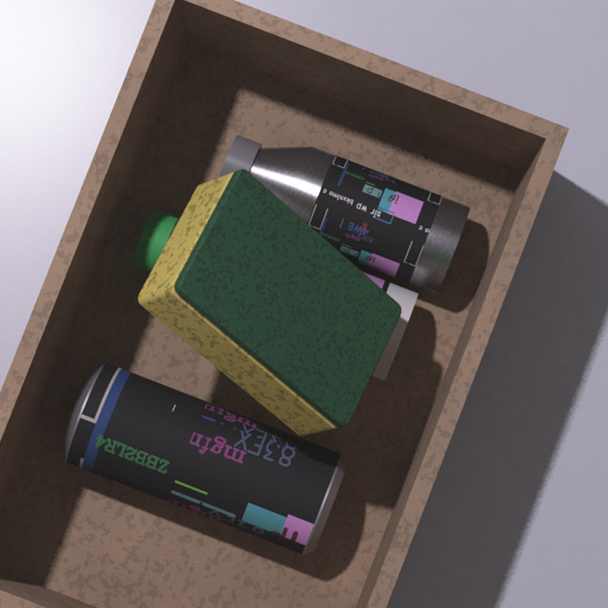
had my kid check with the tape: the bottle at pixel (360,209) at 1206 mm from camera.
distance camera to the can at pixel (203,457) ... 1190 mm
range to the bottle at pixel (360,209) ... 1206 mm
